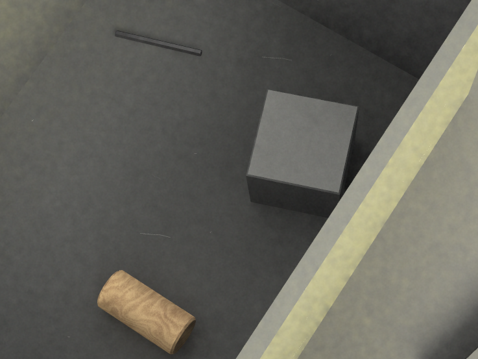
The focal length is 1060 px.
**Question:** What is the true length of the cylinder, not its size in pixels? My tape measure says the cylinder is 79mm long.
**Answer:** No need to estimate: it's 79mm.

